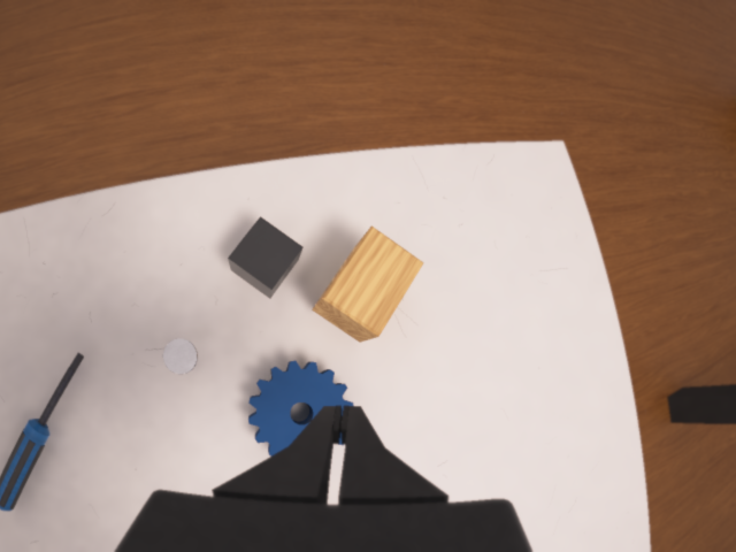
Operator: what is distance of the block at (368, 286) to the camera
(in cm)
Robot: 21.6 cm
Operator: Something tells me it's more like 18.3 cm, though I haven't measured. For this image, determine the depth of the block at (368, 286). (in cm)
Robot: 21.6 cm
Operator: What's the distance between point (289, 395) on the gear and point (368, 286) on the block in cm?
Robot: 7 cm
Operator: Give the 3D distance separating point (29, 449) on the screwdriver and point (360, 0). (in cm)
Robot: 145.9 cm
